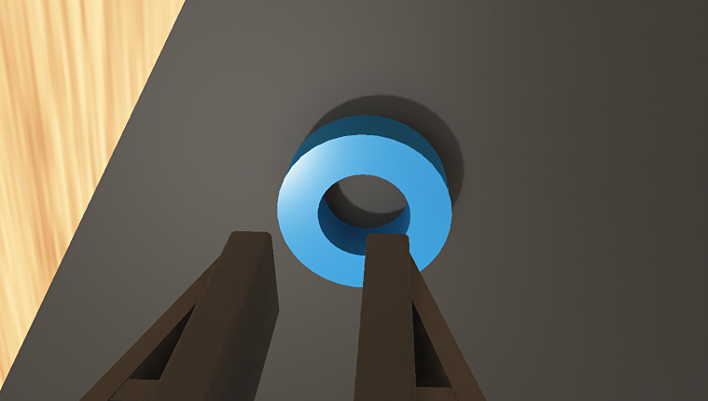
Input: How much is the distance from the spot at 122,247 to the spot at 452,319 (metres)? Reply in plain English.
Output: The direct distance between the spot at 122,247 and the spot at 452,319 works out to 0.139 metres.
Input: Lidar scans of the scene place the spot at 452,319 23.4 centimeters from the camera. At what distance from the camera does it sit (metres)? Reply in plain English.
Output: Seen from the camera, the spot at 452,319 lies at a depth of 0.234 metres.
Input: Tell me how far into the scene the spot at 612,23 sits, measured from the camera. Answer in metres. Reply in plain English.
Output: The depth at the spot at 612,23 is 0.175 metres.
